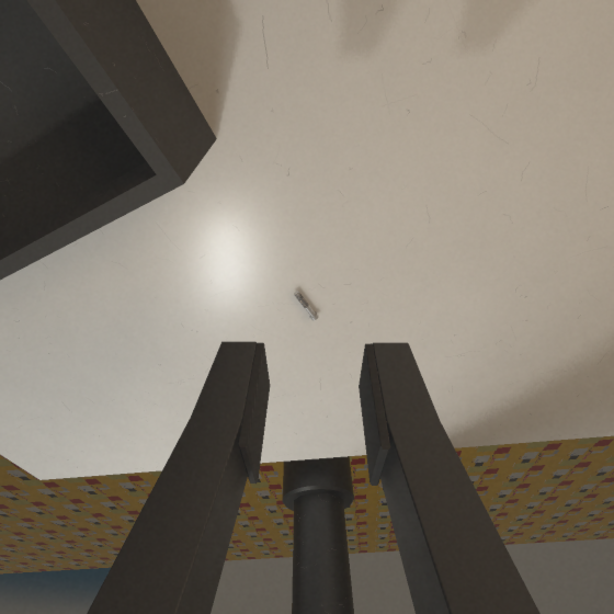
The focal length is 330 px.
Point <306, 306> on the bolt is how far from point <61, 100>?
approx. 16 centimetres
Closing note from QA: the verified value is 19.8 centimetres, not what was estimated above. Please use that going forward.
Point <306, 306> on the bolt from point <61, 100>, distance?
19.8 centimetres
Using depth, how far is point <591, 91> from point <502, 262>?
approx. 11.3 centimetres
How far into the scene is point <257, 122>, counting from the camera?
approx. 19.1 centimetres
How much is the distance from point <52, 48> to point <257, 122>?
approx. 10.4 centimetres
